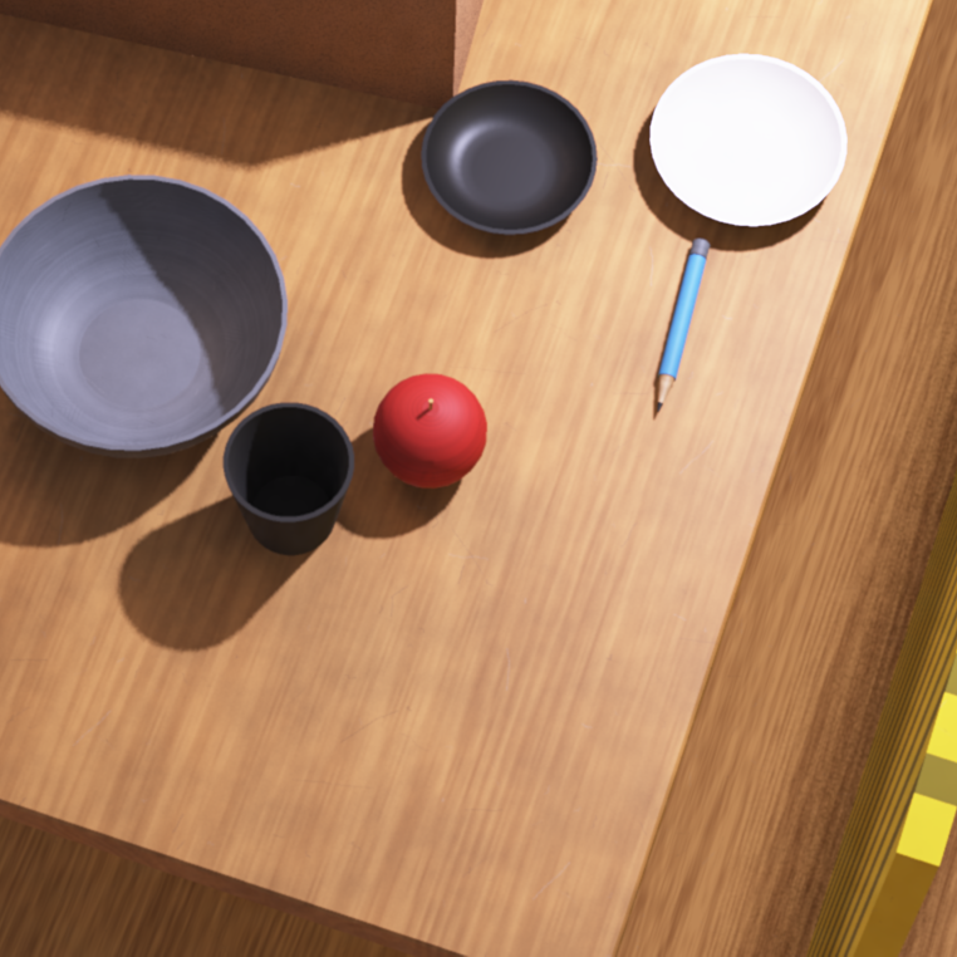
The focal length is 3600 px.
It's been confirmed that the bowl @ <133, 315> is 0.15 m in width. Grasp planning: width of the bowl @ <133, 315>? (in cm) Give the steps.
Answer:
Actual size ≈ 15.0 cm (as stated)
No estimate is needed, so the answer is 15.0 cm.
